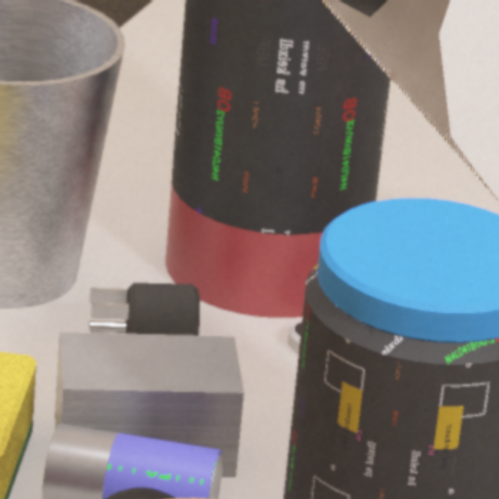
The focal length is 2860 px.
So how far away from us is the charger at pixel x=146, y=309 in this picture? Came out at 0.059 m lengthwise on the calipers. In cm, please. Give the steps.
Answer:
True size = 5.9 cm (given)
Opposite edges: (91, 307), (199, 309)
Apparent size = sqrt((199 - 91)**2 + (309 - 307)**2) = 108 px
Distance = focal length * true size / apparent size = 2860 * 5.9 / 108 = 156.2 cm
